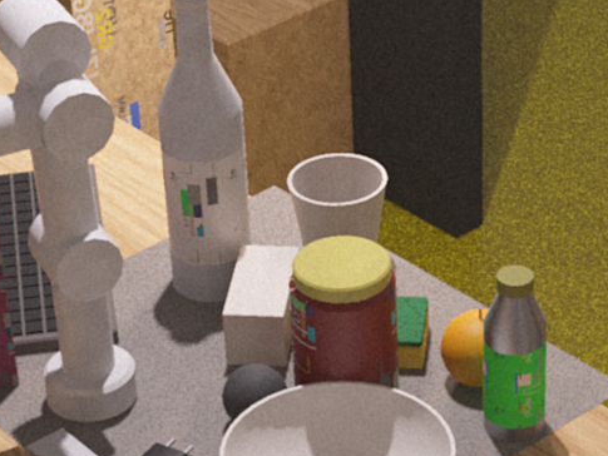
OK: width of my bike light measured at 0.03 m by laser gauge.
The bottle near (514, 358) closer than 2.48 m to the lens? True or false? true
